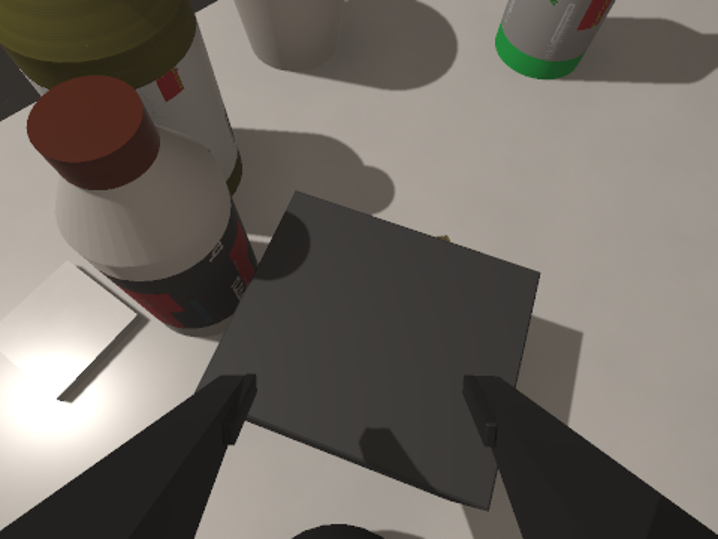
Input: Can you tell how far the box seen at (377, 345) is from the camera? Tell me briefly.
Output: That's 16.5 centimetres.
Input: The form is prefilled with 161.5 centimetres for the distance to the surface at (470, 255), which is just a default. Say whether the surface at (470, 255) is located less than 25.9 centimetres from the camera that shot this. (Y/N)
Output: Y
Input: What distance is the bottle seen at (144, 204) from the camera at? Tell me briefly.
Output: 13.9 centimetres or so.
